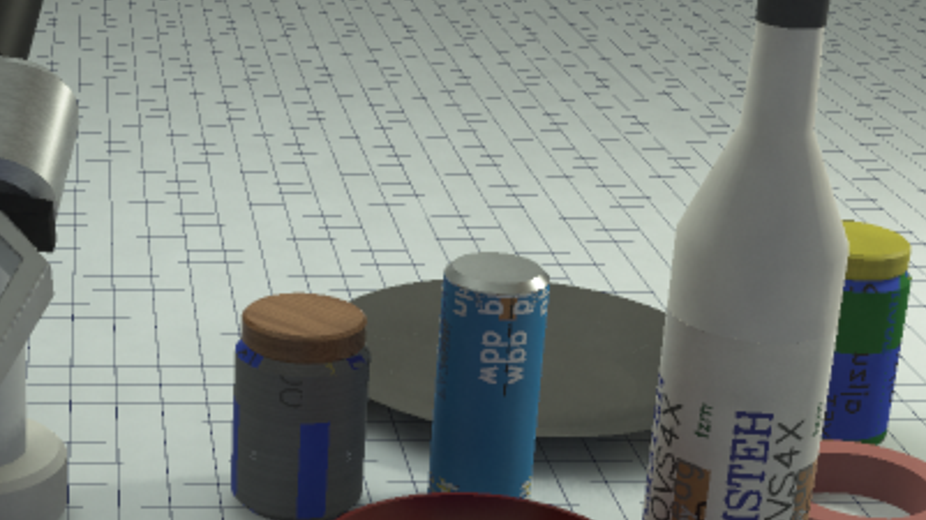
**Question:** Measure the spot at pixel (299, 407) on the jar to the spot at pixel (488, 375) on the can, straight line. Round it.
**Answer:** Roughly 10 cm.

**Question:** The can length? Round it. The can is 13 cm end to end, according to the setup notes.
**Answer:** It's 13 cm, as stated.

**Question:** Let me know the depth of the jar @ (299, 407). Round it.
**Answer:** 104 cm.

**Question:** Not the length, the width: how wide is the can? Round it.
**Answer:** 5 cm

